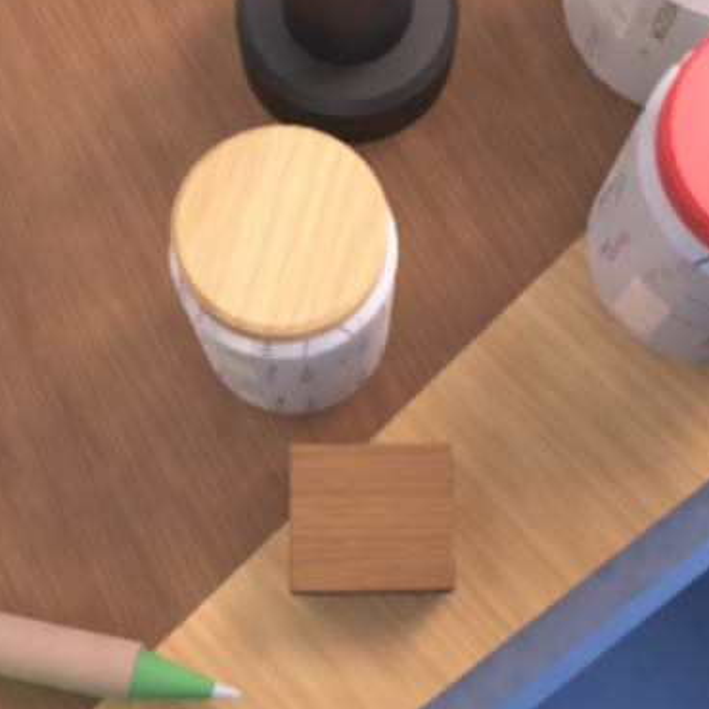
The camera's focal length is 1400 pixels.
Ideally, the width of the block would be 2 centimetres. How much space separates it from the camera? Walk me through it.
True size ≈ 5.0 cm
Opposite edges: (290, 519), (453, 519)
Size in pixels = 453 - 290 = 163 px
Distance from the camera = focal length × true size / size in pixels = 1400 × 5.0 / 163 = 42.9 cm
